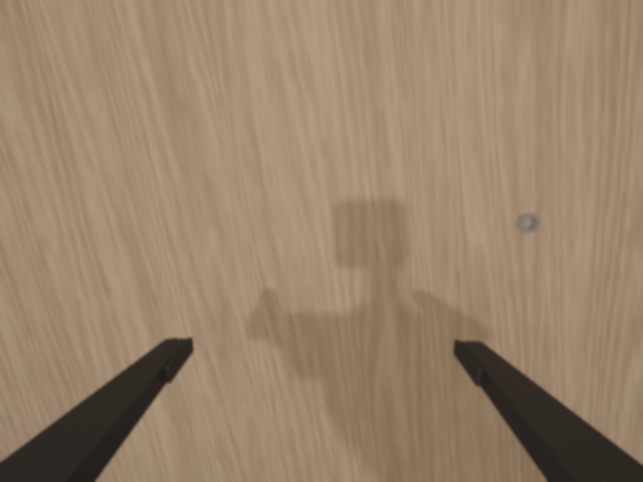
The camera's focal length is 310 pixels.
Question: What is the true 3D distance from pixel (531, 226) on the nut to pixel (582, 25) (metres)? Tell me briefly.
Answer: About 0.1 meters, straight-line.

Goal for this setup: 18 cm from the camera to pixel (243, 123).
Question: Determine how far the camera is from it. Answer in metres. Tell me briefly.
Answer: Around 0.167 meters.

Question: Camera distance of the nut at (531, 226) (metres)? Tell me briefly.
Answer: About 0.17 meters from the camera.

